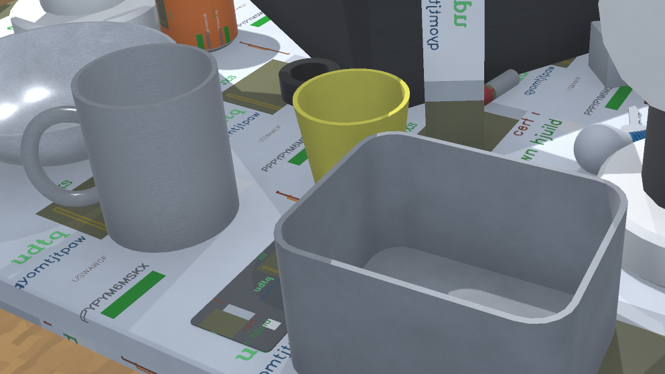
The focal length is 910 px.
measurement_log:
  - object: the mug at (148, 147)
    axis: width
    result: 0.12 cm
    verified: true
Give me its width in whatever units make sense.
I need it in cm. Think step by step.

0.12 cm can't be right, so I'll go by the picture.
Distance ≈ 54.8 cm
Opposite edges: (24, 169), (228, 136)
Span in the image = √((228 - 24)² + (169 - 136)²) = 207 px
True span = distance × span in the image / focal length = 54.8 × 207 / 910 = 12.5 cm
